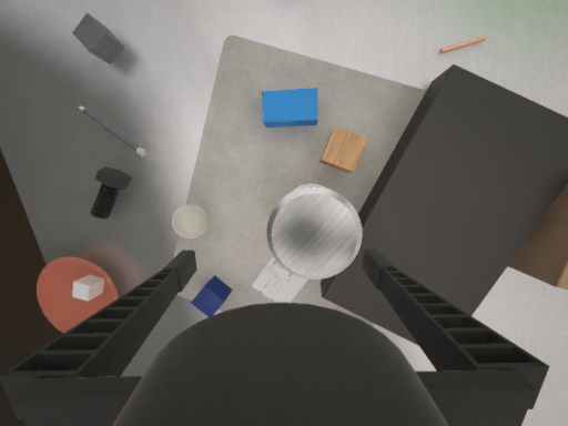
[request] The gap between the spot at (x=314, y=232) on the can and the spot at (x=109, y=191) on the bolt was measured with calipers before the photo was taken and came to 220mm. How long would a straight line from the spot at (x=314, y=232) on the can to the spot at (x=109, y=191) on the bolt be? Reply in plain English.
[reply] Straight-line distance, the spot at (x=314, y=232) on the can to the spot at (x=109, y=191) on the bolt: 220mm.
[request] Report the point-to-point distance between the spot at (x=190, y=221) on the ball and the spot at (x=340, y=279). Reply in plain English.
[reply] Straight-line distance, the spot at (x=190, y=221) on the ball to the spot at (x=340, y=279): 146mm.
